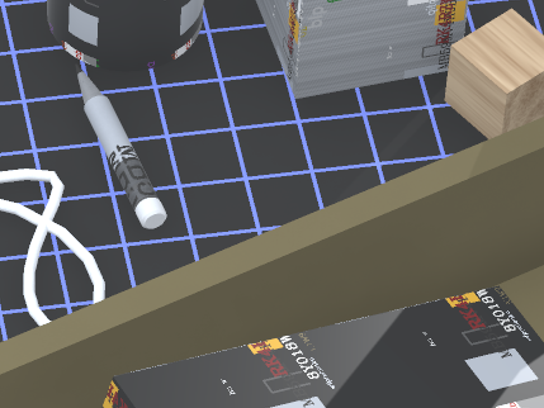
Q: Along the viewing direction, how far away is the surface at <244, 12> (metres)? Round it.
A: About 2 m.
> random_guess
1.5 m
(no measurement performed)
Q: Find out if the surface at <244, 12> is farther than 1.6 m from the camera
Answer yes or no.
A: Yes.
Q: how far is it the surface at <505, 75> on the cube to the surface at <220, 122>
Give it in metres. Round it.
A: About 0.1 m.
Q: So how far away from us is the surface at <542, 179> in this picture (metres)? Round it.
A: About 1.9 m.
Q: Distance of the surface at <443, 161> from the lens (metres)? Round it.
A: About 1.8 m.
